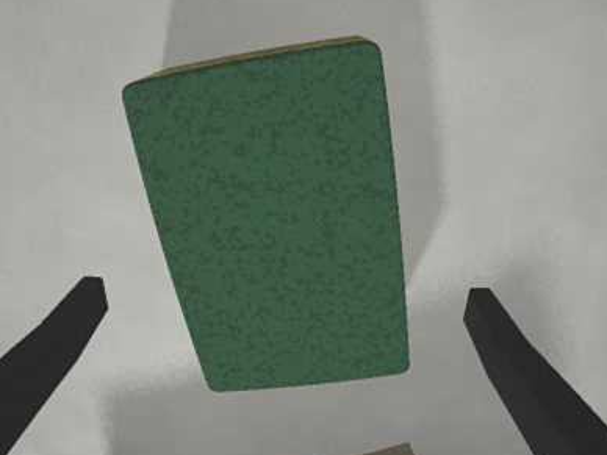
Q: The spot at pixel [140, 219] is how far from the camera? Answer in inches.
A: 7.1 in
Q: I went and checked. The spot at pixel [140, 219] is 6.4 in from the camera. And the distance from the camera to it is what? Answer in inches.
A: 6.4 in
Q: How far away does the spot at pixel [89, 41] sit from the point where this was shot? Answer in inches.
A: 5.4 in
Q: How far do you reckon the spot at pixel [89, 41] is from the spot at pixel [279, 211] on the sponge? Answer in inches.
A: 3.2 in
